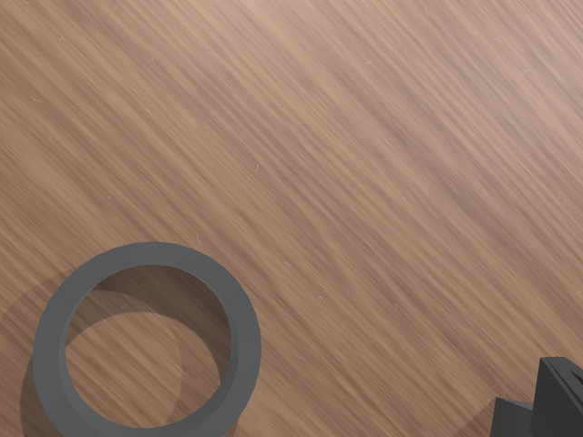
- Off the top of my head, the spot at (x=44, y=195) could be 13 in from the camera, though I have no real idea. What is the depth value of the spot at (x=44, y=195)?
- 11 in
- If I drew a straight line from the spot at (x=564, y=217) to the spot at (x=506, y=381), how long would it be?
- 3.9 in
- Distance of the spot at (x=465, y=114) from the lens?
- 13.1 in
